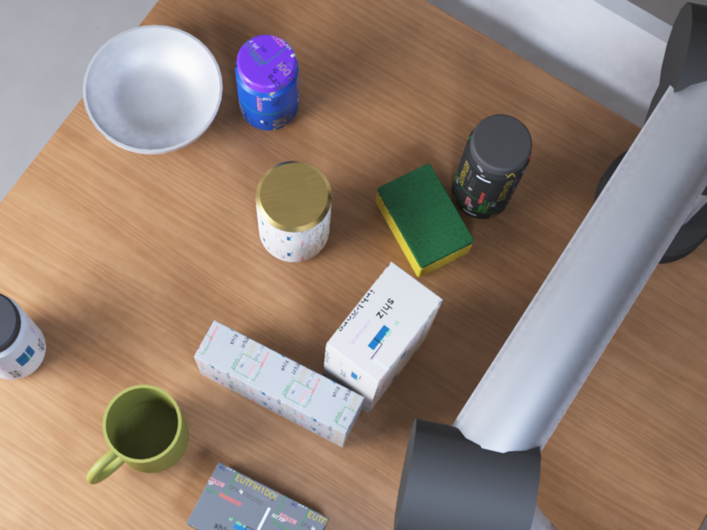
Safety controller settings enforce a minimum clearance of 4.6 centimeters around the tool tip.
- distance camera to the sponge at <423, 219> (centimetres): 125.2
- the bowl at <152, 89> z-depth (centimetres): 131.9
